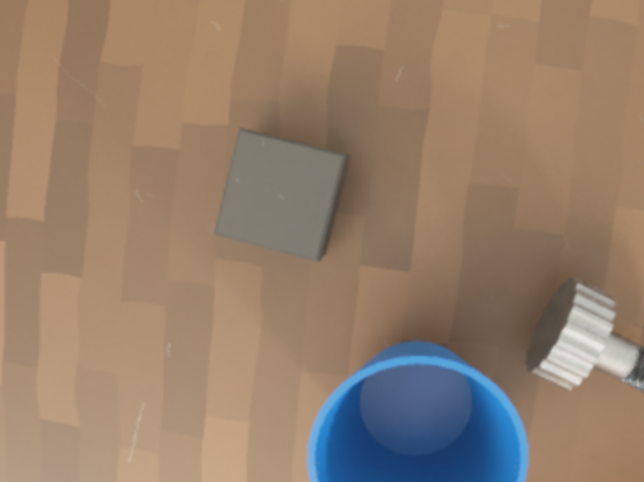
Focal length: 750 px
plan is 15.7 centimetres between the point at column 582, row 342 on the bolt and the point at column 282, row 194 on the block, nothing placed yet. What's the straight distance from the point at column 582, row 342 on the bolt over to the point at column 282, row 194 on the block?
The 3D distance between the point at column 582, row 342 on the bolt and the point at column 282, row 194 on the block comes to 14.4 centimetres.

